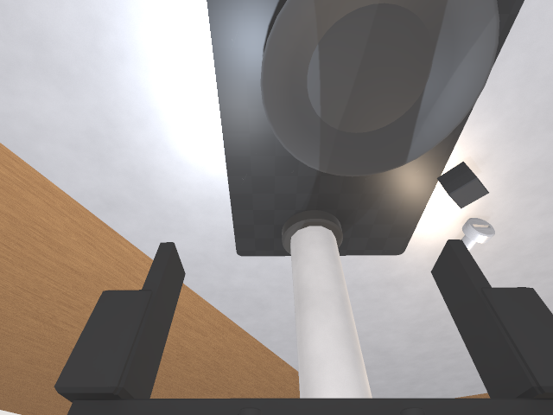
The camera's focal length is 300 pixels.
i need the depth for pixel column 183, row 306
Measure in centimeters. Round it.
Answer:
189
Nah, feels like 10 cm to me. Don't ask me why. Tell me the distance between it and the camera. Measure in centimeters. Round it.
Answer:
189
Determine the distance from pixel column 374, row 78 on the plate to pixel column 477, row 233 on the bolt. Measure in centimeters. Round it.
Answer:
28
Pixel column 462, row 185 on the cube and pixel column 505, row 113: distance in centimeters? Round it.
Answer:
9
